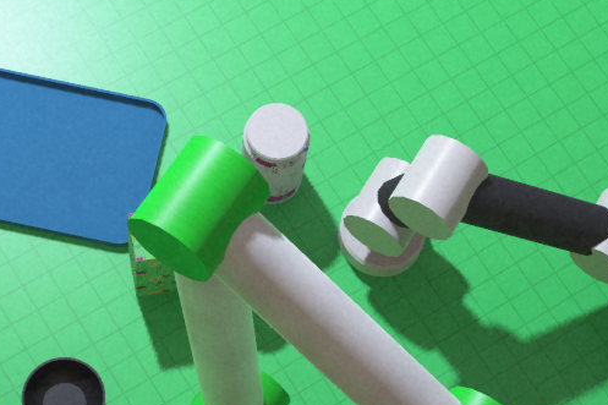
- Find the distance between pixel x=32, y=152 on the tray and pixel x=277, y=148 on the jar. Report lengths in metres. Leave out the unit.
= 0.35
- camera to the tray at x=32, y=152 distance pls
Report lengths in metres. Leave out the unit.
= 2.45
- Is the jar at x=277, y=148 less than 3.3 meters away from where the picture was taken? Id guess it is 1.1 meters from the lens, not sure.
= yes
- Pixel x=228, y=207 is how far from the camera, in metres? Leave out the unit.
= 1.69
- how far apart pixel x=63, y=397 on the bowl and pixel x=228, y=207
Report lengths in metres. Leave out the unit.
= 0.72
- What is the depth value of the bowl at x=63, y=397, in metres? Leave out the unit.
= 2.33
